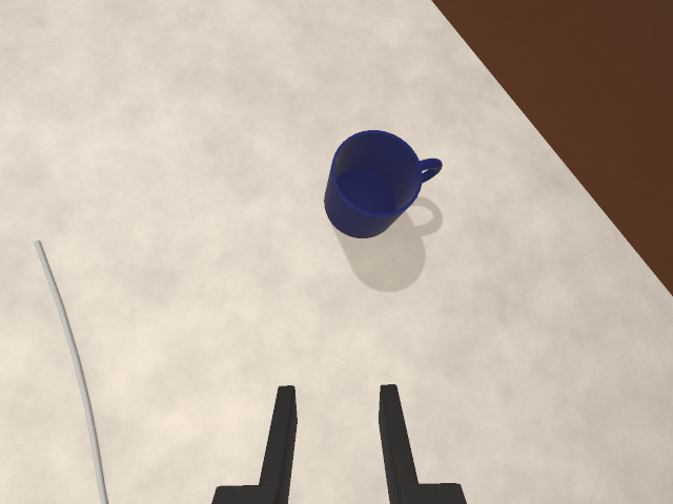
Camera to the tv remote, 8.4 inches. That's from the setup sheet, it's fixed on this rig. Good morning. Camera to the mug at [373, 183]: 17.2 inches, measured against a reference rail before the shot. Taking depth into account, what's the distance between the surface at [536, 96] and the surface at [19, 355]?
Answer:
Approx. 80.1 inches.
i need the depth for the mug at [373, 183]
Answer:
17.2 inches.
